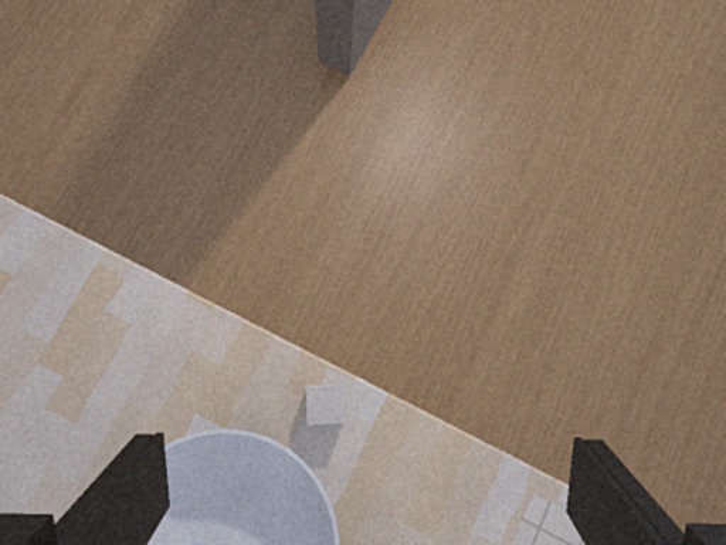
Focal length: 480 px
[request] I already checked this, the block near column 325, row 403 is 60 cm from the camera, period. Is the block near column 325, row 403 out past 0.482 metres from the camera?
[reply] yes
